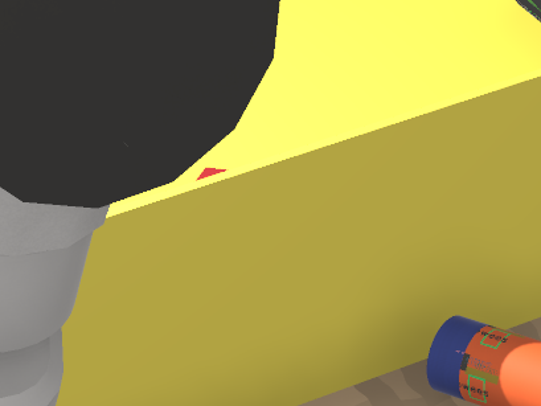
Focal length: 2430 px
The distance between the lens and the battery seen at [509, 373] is 0.984 m.
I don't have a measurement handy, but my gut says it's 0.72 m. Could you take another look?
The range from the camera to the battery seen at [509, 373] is 0.984 m.
